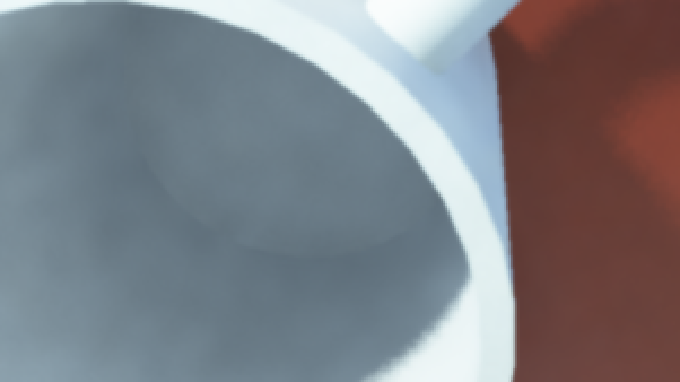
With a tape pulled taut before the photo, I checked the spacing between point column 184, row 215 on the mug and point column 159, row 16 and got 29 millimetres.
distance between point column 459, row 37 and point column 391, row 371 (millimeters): 45
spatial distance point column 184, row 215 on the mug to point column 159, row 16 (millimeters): 29
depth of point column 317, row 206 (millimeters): 144
